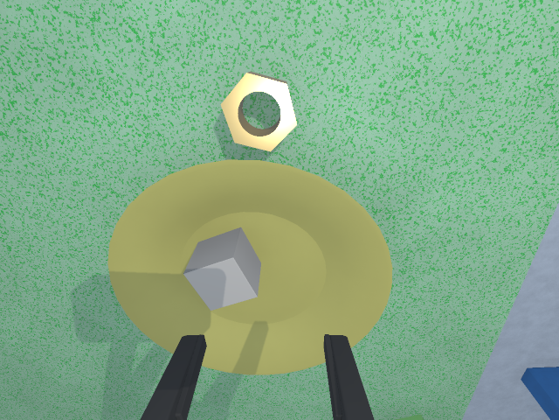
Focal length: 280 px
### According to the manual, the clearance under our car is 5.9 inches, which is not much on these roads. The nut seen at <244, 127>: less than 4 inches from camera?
nope

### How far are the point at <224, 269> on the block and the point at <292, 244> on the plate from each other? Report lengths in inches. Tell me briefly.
Estimated: 2 inches.

